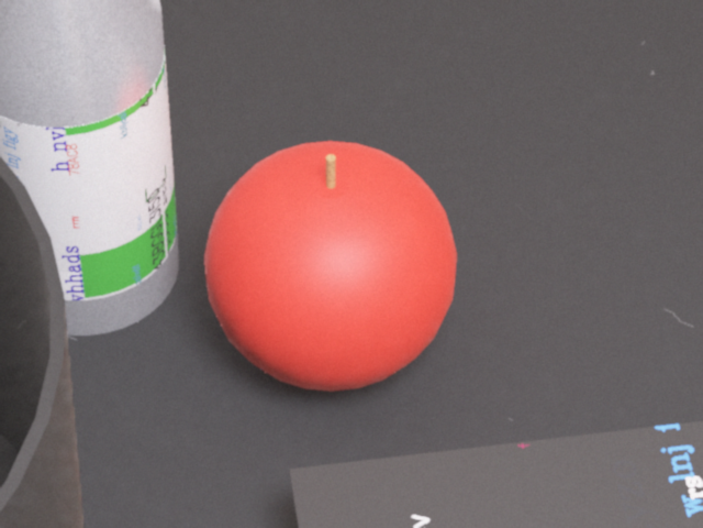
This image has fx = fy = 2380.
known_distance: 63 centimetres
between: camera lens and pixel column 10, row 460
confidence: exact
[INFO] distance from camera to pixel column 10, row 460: 63 centimetres
